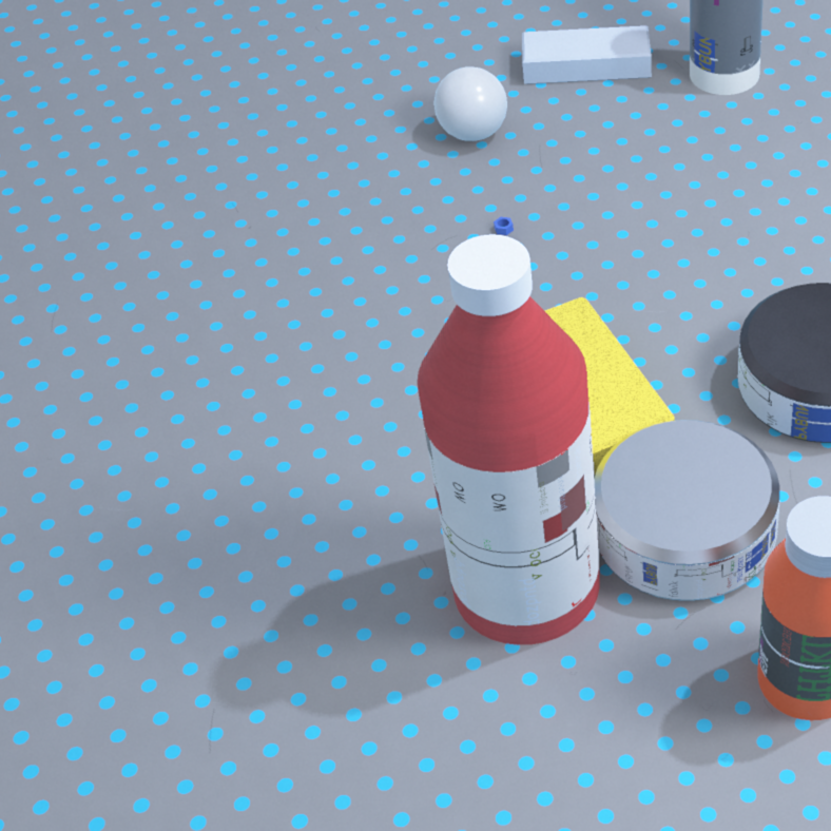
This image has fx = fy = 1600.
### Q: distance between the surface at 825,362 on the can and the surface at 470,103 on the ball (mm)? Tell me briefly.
Just about 282 mm.

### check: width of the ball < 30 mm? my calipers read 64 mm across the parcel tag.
no

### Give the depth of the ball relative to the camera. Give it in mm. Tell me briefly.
Looks like 920 mm.

